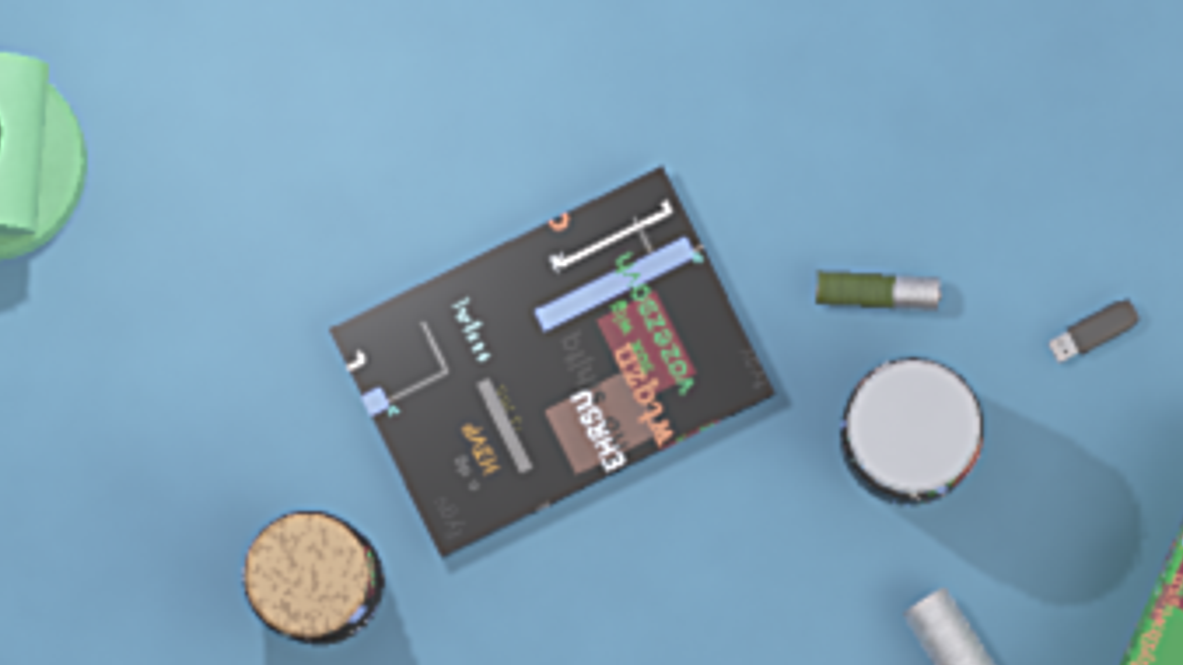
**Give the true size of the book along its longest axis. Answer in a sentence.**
That's around 0.19m.

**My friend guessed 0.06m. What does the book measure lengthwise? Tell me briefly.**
Around 0.19m, longest side.

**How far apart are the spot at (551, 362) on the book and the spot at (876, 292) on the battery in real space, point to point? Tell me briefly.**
Looks like 0.18m.

